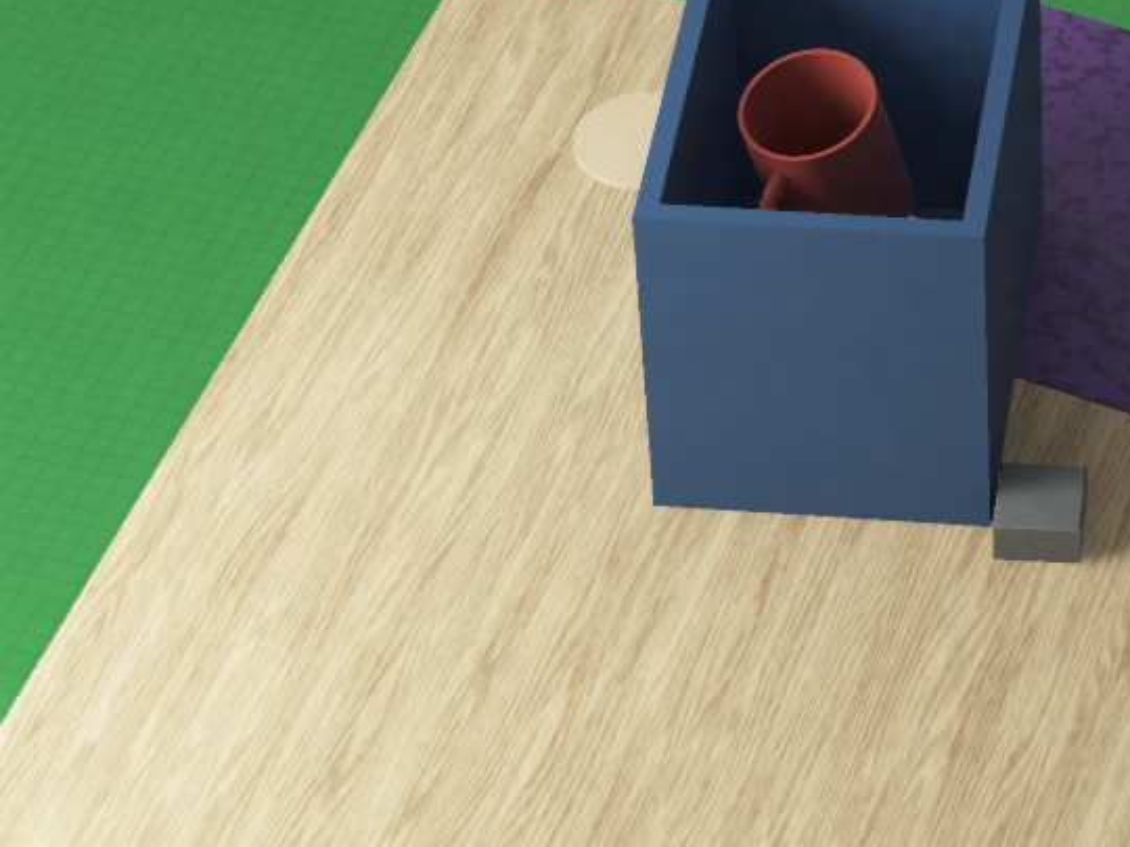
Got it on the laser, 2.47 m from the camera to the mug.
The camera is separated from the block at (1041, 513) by 2.41 m.
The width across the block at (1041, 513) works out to 0.04 m.
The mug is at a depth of 2.47 m.
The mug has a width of 0.06 m.
